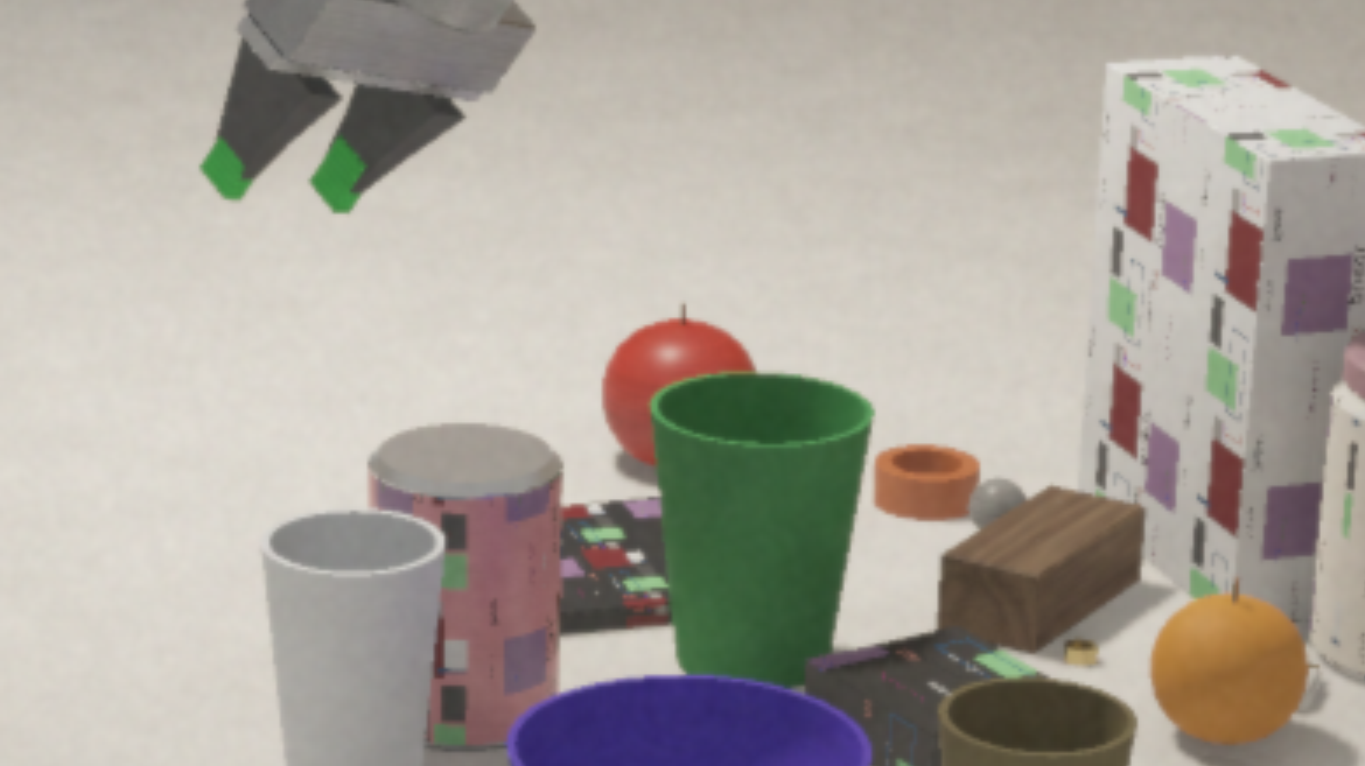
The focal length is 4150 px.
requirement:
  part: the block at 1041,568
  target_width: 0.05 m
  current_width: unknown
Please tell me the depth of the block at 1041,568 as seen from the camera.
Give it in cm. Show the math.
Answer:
Actual span ≈ 5.6 cm
Endpoints: (1008, 515), (1077, 625)
Span in pixels = √((1077 - 1008)² + (625 - 515)²) = 130 px
Distance = focal length × actual span / span in pixels = 4150 × 5.6 / 130 = 178.8 cm
